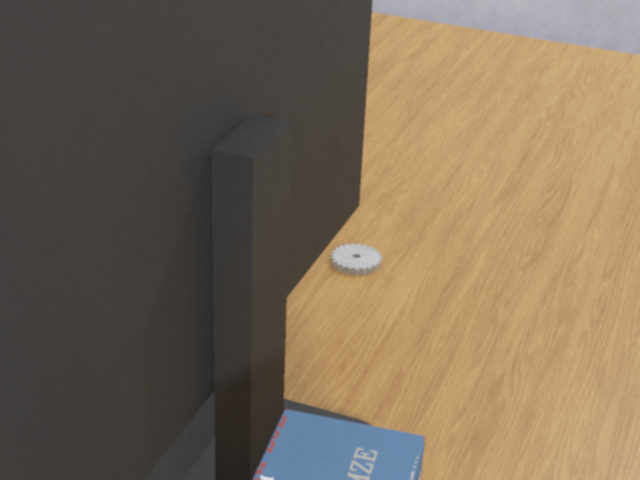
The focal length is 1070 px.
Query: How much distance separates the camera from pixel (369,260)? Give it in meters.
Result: 1.026
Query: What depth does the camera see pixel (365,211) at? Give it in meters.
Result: 1.129
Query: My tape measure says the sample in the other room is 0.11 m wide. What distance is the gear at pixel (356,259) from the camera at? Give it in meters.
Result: 1.027
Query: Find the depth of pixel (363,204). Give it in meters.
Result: 1.143
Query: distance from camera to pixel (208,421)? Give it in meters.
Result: 0.804
